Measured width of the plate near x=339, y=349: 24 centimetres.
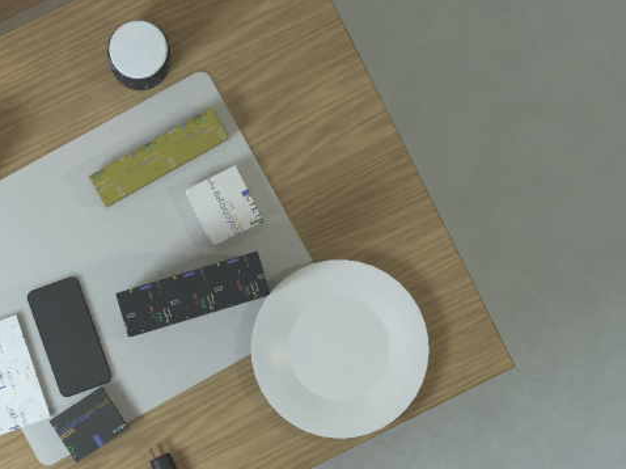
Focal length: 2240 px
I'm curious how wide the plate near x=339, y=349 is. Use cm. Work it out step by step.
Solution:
Actual span ≈ 24.0 cm (your figure)
There's nothing to calculate: the width is 24.0 cm.
